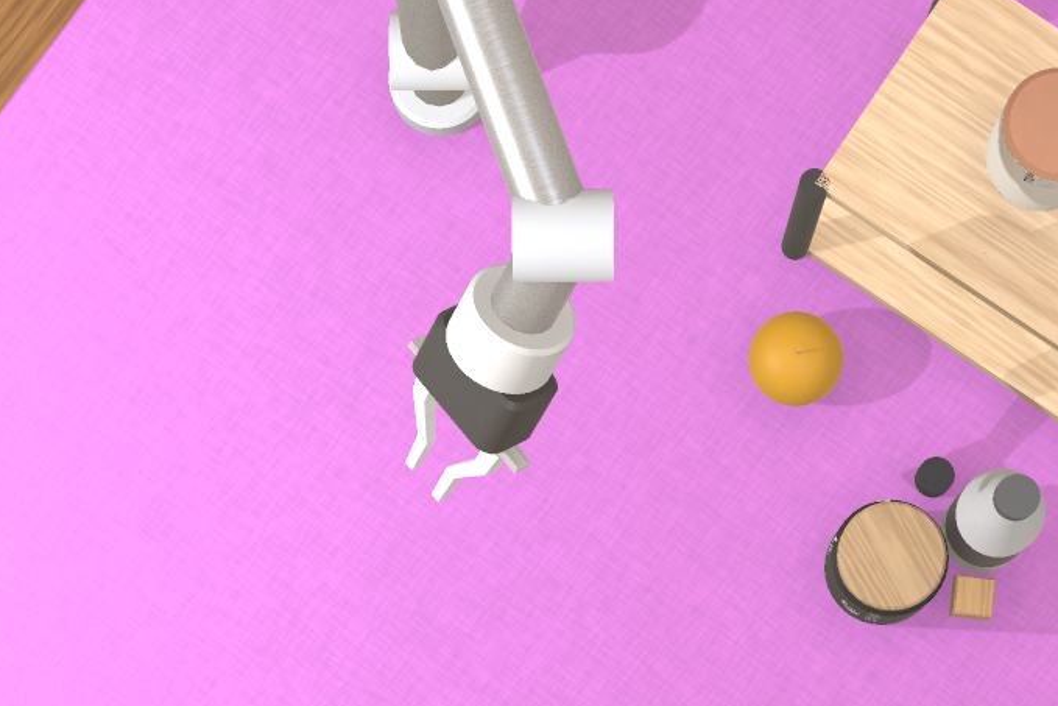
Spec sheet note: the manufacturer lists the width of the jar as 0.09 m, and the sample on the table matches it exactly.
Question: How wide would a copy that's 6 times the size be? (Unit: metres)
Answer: 0.54

